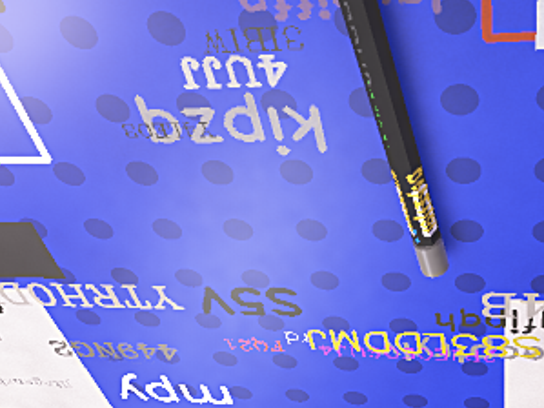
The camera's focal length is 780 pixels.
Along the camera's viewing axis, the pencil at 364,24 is 166 millimeters out.
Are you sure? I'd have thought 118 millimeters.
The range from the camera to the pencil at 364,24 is 166 millimeters.
